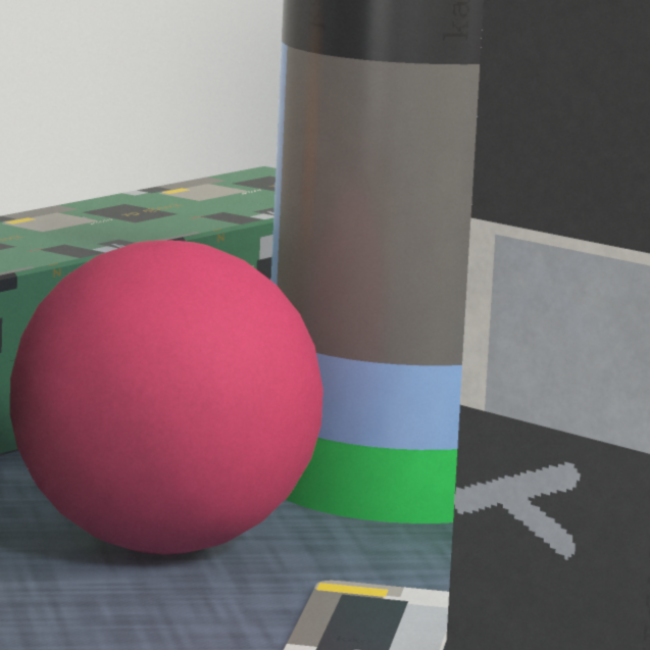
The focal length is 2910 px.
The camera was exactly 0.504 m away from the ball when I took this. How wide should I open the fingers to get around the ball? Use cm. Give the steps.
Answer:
Distance = 50.4 cm (as stated)
Endpoints: (10, 397), (321, 397)
Apparent size = 321 - 10 = 311 px
Actual size = distance * apparent size / focal length = 50.4 * 311 / 2910 = 5.4 cm
